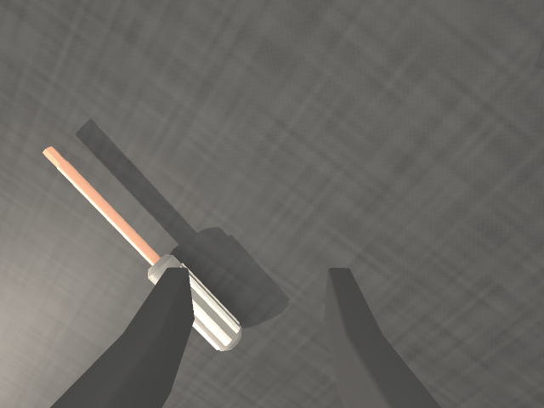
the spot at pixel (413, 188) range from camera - 15 cm
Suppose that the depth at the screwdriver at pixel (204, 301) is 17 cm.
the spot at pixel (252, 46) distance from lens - 14 cm
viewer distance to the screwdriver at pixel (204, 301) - 17 cm
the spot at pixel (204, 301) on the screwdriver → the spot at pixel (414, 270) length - 11 cm
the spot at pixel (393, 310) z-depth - 17 cm
